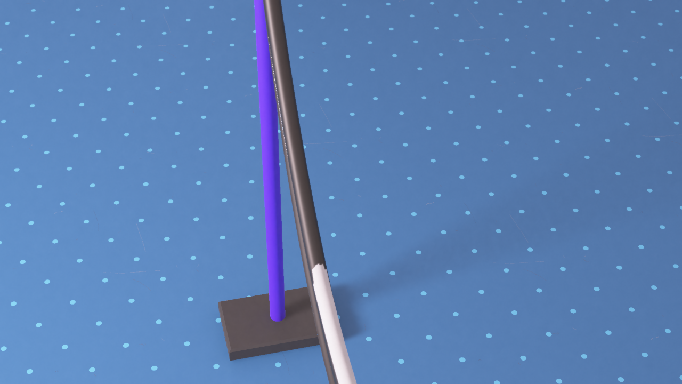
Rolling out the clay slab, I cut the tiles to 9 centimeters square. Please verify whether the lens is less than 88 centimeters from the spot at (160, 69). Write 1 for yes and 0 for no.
0
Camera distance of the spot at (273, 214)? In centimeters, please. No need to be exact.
~100 centimeters
